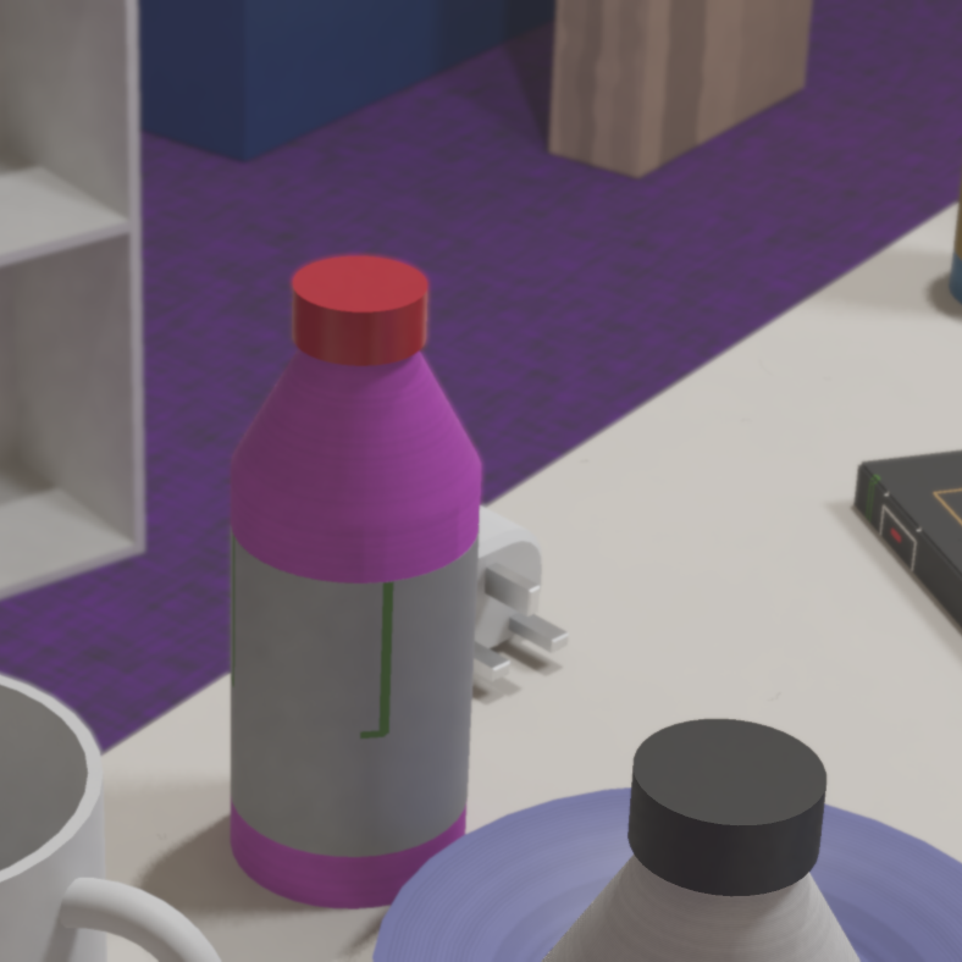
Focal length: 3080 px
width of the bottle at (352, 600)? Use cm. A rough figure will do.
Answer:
6
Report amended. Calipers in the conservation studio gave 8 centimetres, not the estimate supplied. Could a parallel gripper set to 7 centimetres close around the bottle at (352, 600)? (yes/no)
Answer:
no
